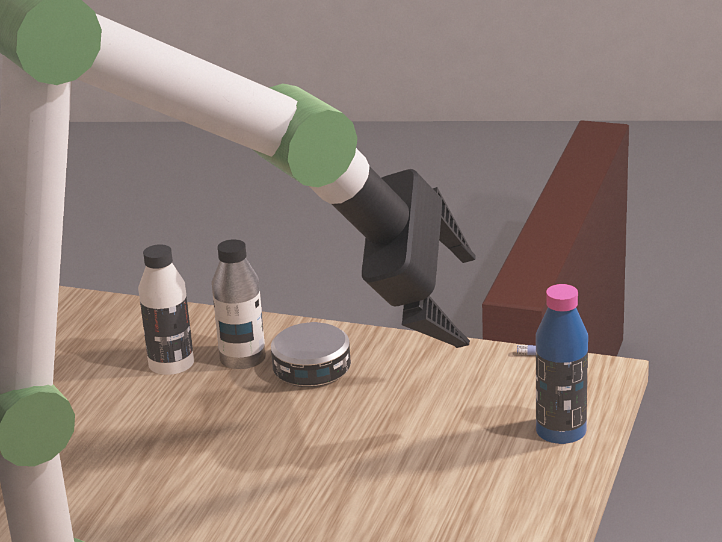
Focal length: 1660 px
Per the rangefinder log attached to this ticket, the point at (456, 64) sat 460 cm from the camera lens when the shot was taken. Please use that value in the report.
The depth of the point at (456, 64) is 460 cm.
